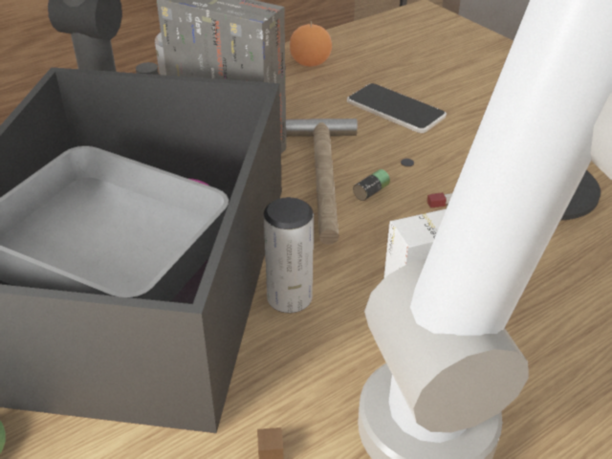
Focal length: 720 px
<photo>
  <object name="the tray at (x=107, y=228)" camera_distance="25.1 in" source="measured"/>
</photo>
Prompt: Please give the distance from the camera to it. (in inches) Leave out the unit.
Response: 25.1

